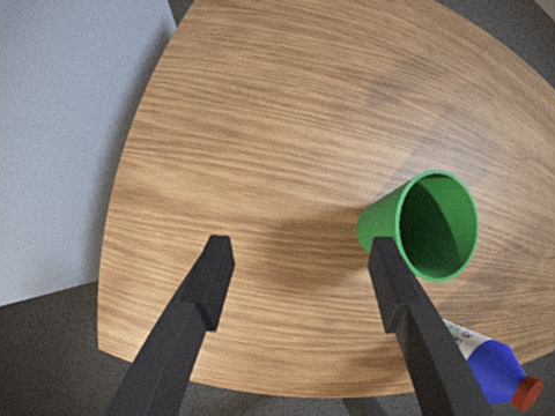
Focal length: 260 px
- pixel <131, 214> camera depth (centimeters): 25.4
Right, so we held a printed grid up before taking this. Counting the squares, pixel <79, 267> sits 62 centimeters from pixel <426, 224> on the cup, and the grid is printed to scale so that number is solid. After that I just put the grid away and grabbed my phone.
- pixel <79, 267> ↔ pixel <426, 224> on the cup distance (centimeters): 62
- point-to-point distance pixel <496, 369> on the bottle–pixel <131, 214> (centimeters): 38.4
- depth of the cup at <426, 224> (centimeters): 22.6
